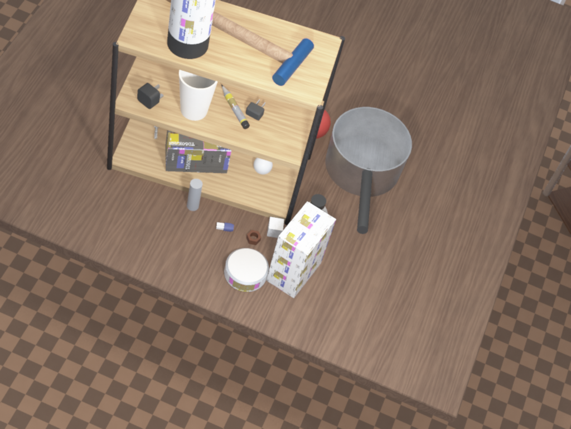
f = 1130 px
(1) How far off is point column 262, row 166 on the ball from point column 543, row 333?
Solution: 1.25 m
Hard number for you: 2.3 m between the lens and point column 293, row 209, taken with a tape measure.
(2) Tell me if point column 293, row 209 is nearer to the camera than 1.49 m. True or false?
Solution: False
